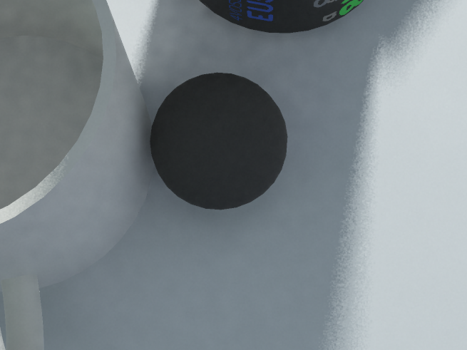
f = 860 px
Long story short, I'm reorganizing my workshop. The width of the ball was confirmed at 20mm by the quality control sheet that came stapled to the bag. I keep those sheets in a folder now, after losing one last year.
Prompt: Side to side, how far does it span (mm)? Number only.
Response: 20

